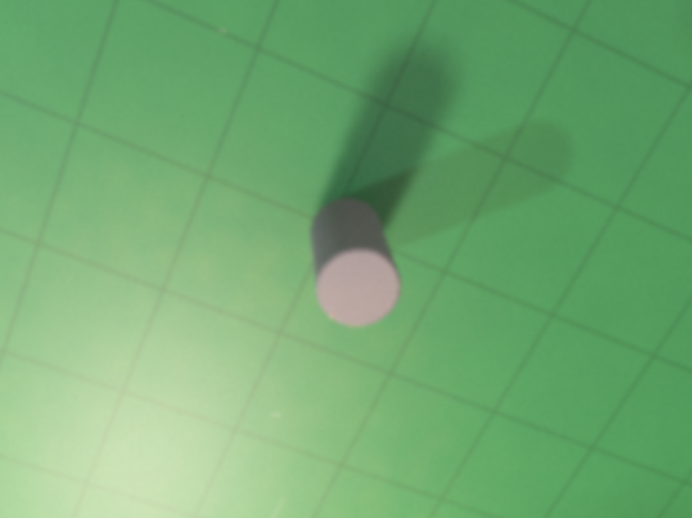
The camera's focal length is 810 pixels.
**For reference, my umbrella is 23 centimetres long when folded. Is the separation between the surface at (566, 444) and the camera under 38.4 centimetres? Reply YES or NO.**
YES.

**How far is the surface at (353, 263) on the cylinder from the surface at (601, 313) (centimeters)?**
It's about 9.7 centimetres.

